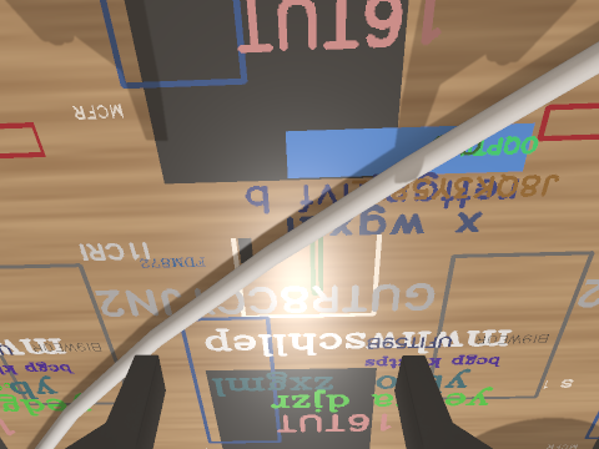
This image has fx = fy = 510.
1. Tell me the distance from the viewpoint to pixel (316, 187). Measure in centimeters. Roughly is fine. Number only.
15
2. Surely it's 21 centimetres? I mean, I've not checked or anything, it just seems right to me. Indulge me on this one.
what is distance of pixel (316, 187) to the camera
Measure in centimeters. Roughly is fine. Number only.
15
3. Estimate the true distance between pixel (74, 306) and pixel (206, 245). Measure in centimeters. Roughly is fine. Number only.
6
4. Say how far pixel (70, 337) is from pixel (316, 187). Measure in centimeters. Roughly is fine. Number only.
11
